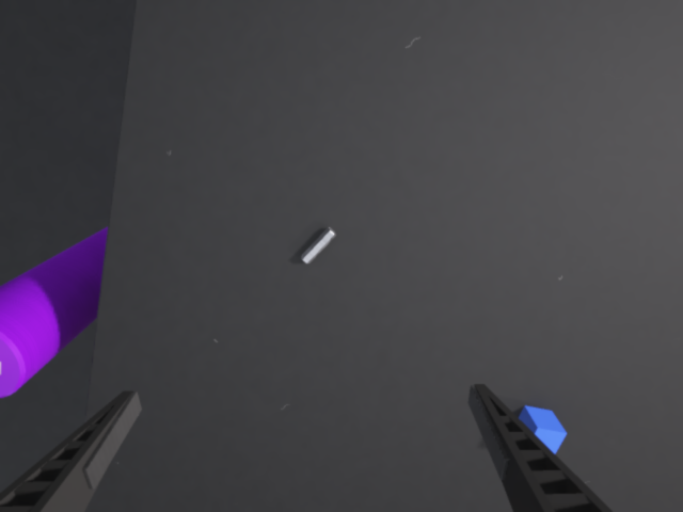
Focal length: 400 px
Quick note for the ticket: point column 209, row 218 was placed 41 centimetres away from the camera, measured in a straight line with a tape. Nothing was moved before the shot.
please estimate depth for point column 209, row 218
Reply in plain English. Measured from the camera, point column 209, row 218 is 41 centimetres away.
